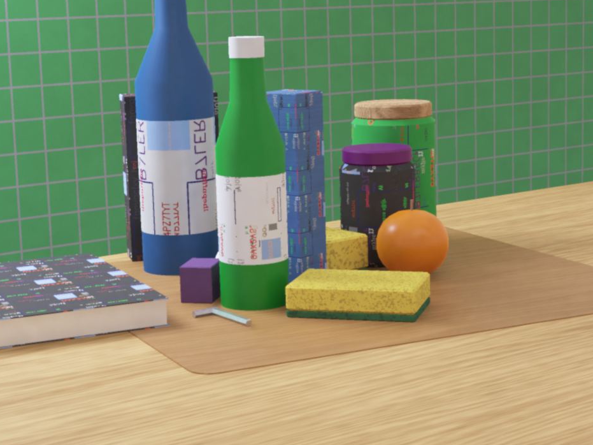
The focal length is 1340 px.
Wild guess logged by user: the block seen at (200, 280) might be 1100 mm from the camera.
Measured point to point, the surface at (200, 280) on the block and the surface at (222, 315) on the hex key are 66 mm apart.
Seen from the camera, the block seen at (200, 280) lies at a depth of 1177 mm.
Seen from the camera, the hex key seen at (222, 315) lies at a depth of 1121 mm.
